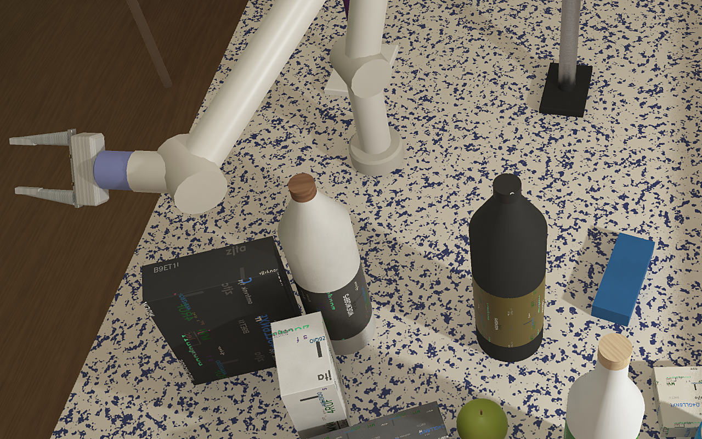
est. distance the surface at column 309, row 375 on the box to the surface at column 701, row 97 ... 0.796 meters
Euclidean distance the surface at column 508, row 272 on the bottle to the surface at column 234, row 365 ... 0.406 meters
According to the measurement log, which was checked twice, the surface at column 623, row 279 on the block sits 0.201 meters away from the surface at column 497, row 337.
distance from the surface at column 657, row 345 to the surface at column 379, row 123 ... 0.501 meters
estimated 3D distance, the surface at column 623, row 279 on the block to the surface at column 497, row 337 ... 0.201 meters
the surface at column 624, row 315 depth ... 1.125 meters
